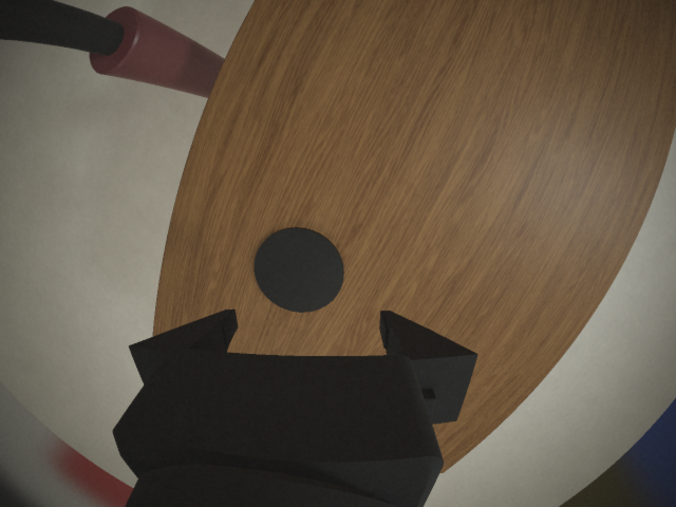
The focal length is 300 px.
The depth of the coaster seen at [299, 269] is 12.7 inches.
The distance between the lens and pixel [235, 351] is 14.7 inches.
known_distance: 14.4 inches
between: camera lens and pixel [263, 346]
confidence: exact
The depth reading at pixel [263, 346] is 14.4 inches.
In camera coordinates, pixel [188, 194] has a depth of 11.9 inches.
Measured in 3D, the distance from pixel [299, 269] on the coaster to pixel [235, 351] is 6.2 inches.
